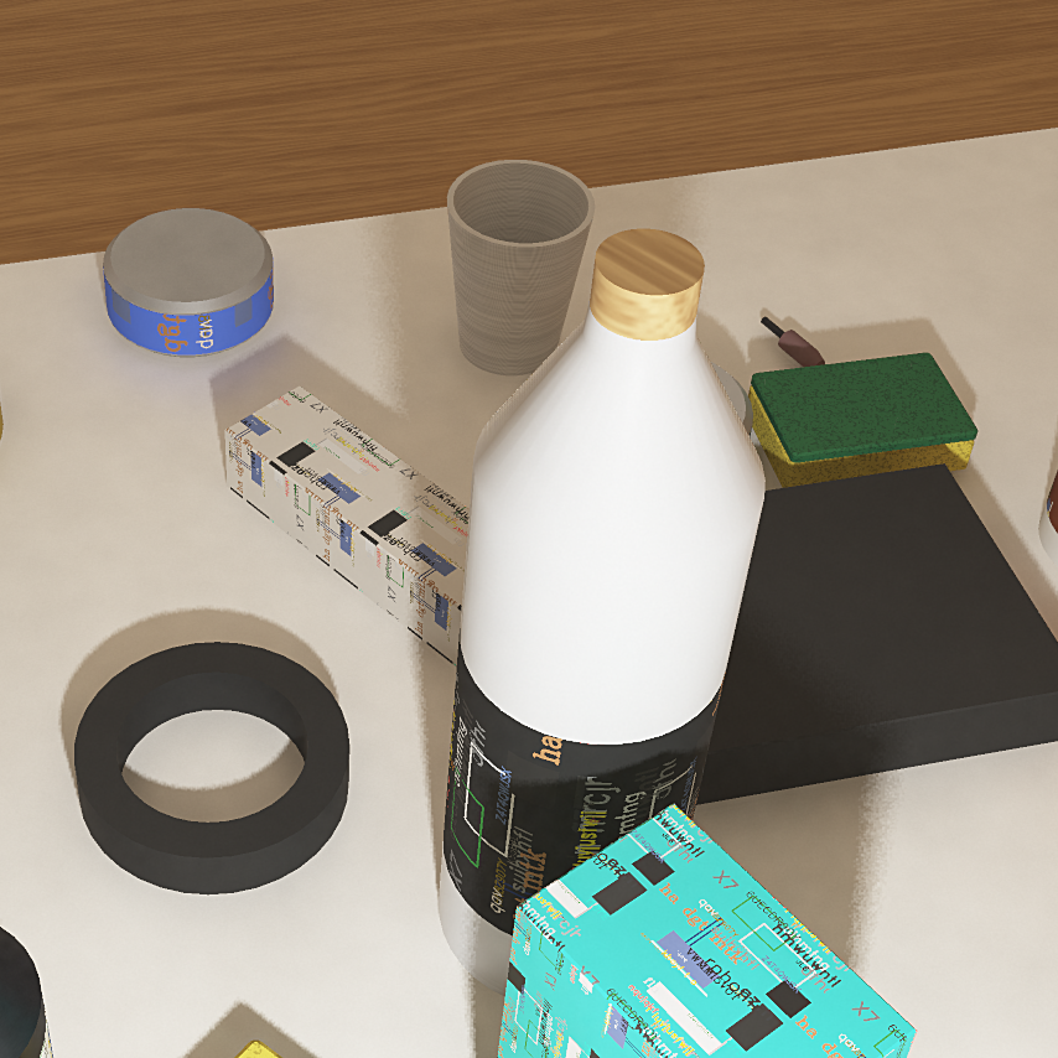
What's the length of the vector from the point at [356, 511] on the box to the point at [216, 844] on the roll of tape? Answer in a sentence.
From the point at [356, 511] on the box to the point at [216, 844] on the roll of tape it is 7 in.
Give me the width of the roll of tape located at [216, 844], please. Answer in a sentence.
The span of the roll of tape located at [216, 844] from edge to edge is 4.2 in.
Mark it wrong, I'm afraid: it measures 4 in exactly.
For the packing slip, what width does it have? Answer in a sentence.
Width-wise, the roll of tape located at [216, 844] comes in at 4 in.
